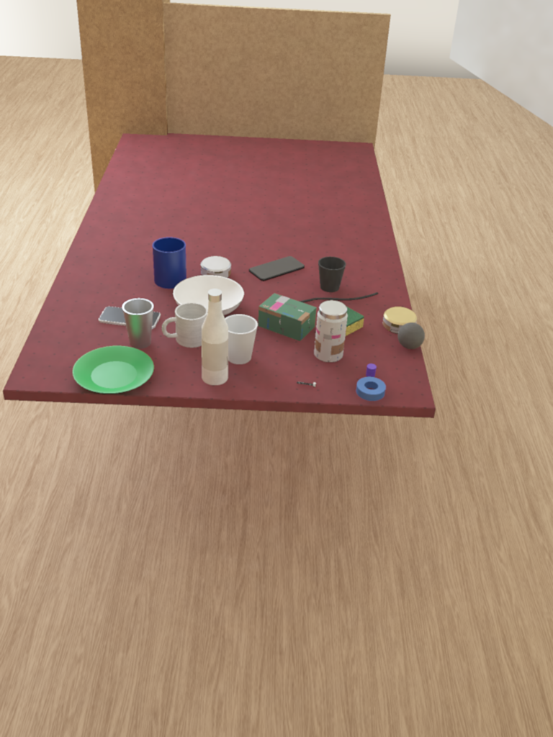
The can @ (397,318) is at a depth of 205 cm.
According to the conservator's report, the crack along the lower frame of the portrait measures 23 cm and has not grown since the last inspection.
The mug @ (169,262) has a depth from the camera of 213 cm.
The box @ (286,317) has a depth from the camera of 198 cm.
